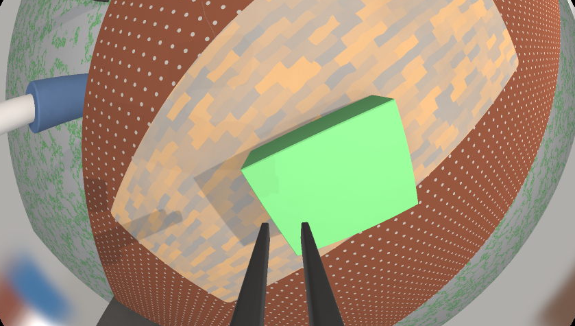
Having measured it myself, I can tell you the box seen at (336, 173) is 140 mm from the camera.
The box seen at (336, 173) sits 140 mm from the camera.
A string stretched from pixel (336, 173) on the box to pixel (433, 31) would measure 173 mm.
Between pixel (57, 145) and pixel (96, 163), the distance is 2210 mm.
